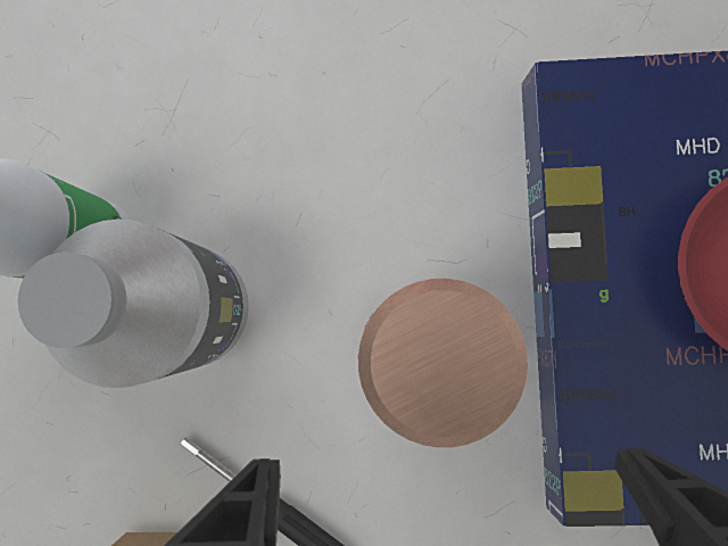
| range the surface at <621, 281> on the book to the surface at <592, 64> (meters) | 0.104 |
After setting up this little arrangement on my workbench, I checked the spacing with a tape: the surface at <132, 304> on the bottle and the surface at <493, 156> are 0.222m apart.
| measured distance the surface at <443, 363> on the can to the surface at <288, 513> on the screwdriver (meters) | 0.174 |
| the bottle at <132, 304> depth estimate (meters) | 0.233 |
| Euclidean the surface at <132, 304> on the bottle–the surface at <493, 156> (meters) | 0.222 |
